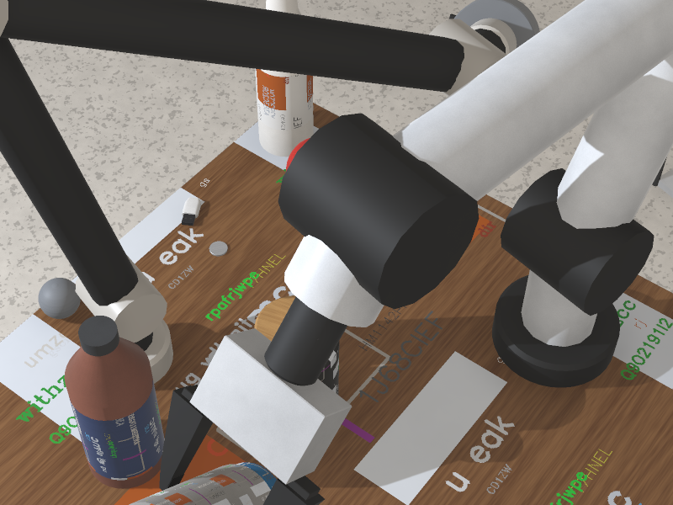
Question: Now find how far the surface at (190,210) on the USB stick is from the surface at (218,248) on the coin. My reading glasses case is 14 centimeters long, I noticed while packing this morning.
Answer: ~5.6 centimeters

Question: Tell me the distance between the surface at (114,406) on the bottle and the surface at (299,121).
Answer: ~44 centimeters

